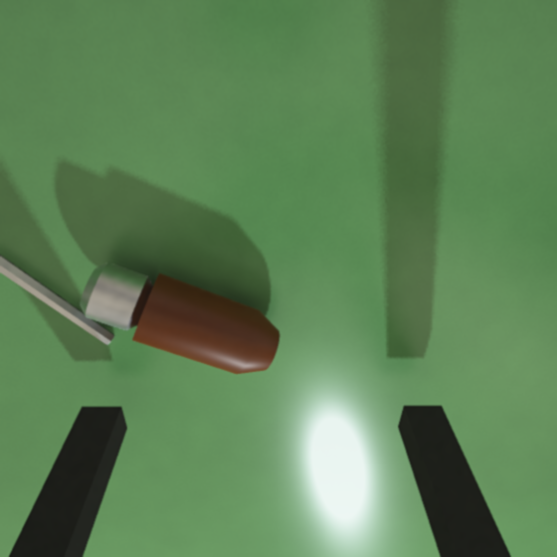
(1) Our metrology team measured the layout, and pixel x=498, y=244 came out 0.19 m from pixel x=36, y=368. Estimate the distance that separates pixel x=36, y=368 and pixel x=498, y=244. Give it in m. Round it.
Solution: 0.19 m
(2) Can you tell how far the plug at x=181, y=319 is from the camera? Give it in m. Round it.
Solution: 0.13 m
